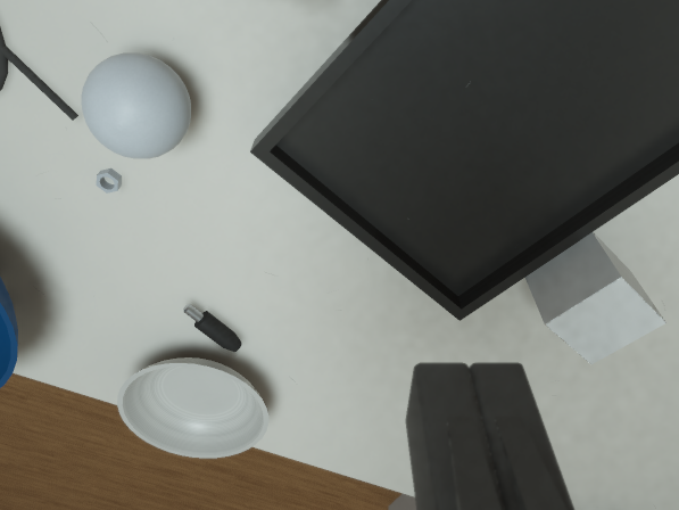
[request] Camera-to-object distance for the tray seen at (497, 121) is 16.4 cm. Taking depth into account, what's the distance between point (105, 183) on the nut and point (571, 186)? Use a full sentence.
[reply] Measured in 3D, the distance from point (105, 183) on the nut to point (571, 186) is 15.9 cm.
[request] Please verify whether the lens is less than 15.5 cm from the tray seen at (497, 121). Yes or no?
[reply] No.
